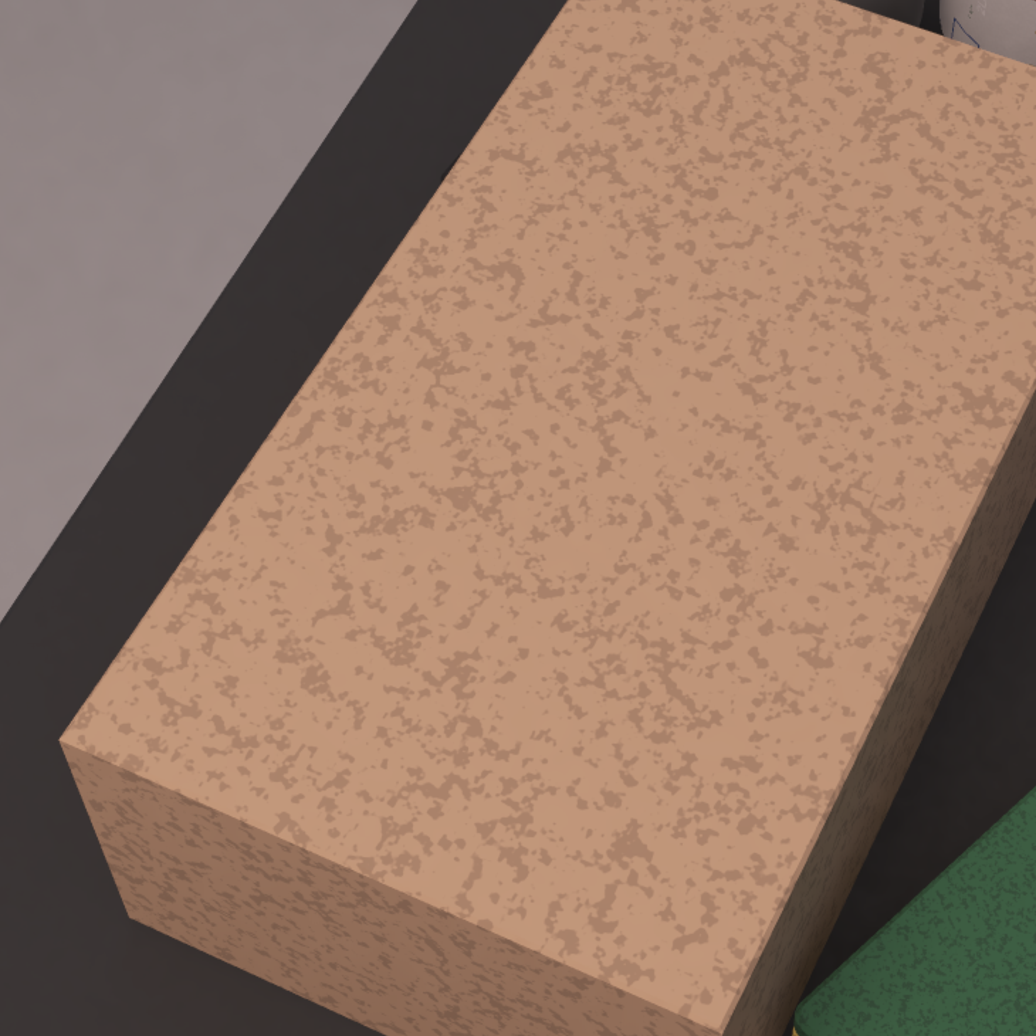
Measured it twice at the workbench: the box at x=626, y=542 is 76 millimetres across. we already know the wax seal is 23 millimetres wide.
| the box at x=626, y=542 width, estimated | 76 millimetres |
